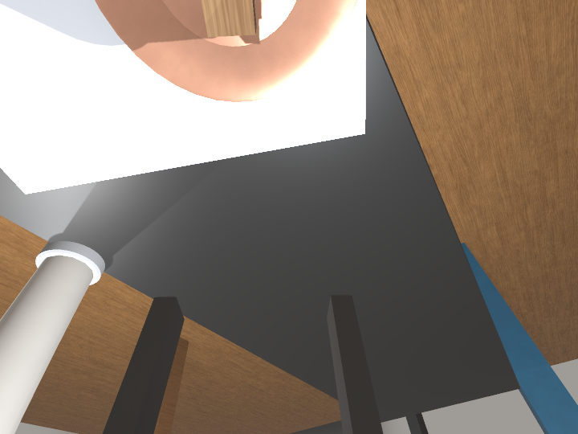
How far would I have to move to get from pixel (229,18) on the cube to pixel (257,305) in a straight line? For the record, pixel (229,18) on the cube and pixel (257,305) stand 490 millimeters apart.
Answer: 490 millimeters
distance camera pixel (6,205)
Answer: approximately 405 millimeters
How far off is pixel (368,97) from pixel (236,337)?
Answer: approximately 570 millimeters
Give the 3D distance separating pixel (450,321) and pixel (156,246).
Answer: approximately 650 millimeters
